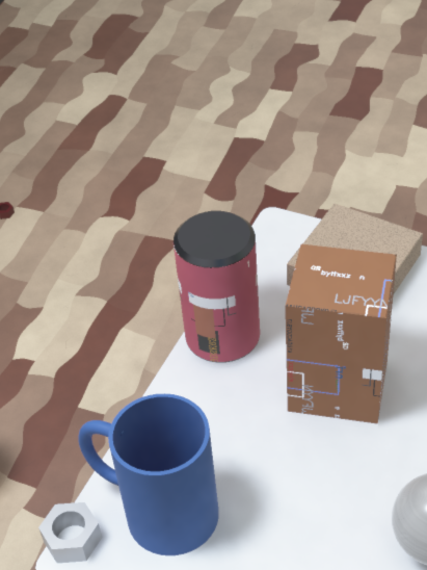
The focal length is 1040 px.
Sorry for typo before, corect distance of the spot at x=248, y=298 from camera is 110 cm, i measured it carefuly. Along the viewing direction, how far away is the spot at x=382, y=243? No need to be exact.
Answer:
122 cm
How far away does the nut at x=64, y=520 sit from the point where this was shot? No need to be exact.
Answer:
101 cm
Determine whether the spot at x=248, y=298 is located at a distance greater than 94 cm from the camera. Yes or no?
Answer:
Yes
